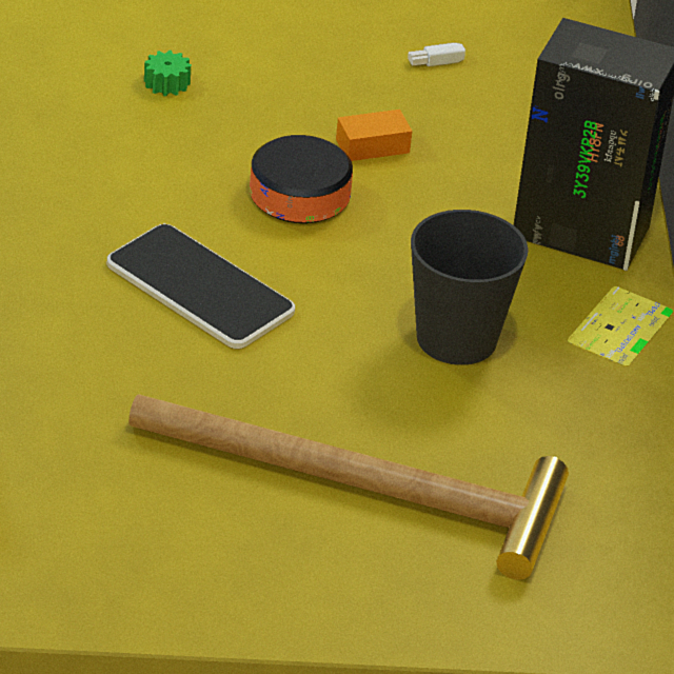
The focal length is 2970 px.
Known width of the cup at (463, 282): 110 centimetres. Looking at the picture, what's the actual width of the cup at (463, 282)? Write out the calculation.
110 centimetres can't be right, so I'll go by the picture.
Depth ≈ 228.9 cm
Edge pixels: (414, 287), (516, 287)
Apparent span = 516 - 414 = 102 px
Physical span = depth · apparent span / focal length = 228.9 · 102 / 2970 = 7.9 cm
